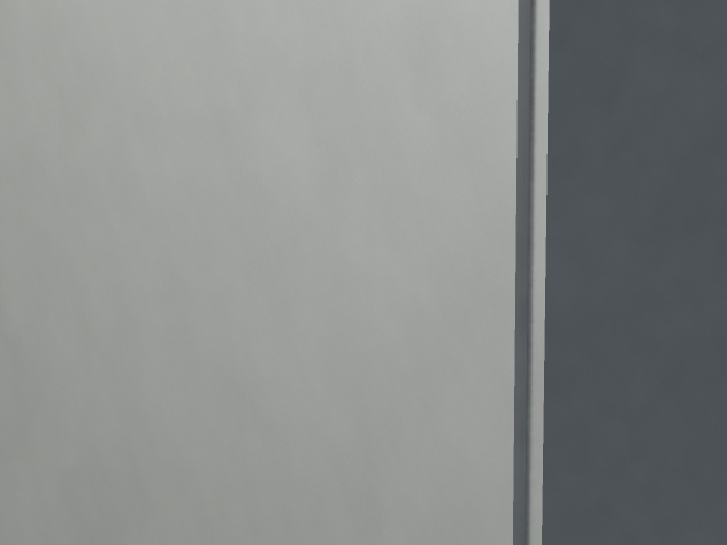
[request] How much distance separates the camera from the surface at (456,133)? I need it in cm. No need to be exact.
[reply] 107 centimeters
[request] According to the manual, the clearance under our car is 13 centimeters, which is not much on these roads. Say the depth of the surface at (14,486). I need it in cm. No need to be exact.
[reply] 138 centimeters
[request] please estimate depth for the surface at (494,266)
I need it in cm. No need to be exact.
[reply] 107 centimeters
